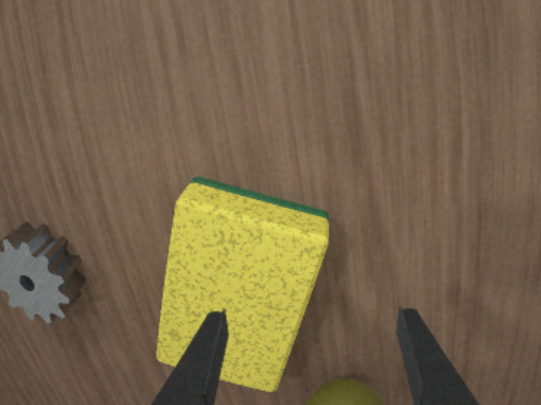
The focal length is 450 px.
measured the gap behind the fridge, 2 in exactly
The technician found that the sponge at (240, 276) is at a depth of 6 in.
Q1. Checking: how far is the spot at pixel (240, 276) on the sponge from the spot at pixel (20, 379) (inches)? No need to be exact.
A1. 7 in

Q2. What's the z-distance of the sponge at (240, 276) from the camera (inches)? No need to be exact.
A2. 6 in

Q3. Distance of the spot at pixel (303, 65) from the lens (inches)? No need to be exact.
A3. 6 in

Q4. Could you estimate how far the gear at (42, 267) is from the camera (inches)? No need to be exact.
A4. 7 in

